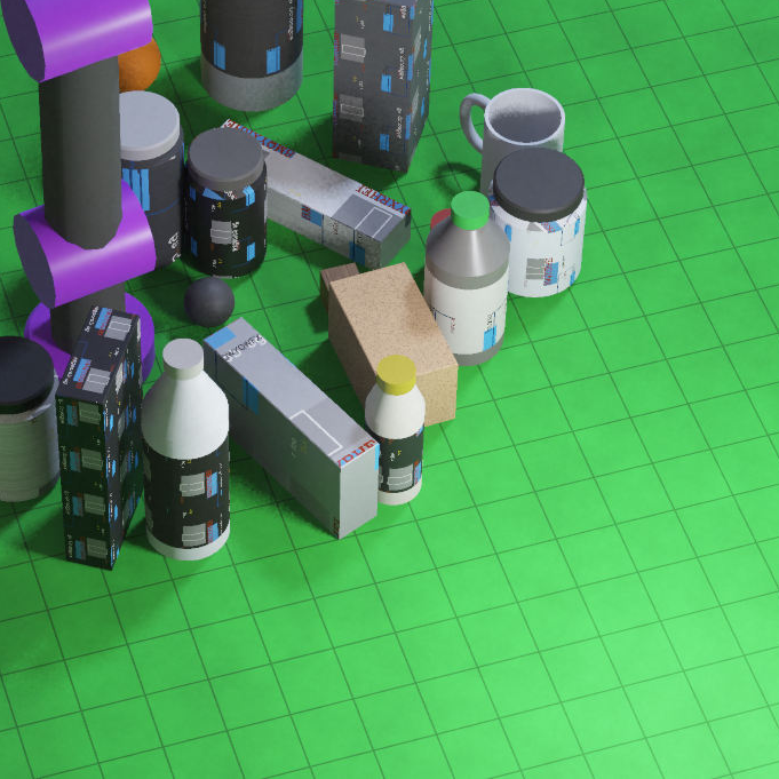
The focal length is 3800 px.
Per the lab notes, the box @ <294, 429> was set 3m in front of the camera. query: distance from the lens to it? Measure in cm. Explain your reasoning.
Distance = 300.0 cm (from the question)
So the depth is 300.0 cm.
